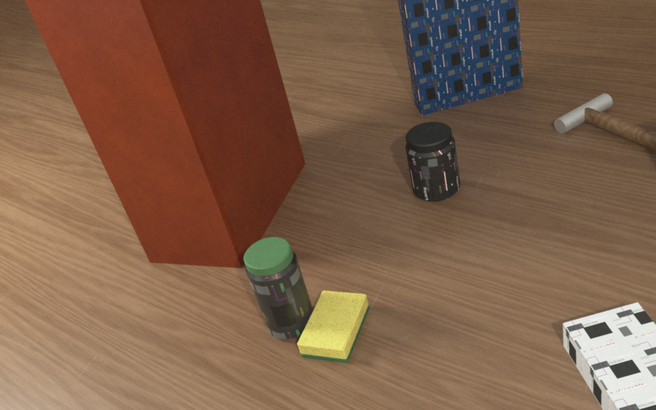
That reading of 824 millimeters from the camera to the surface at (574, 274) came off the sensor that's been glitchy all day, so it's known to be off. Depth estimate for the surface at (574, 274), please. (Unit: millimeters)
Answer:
907 millimeters
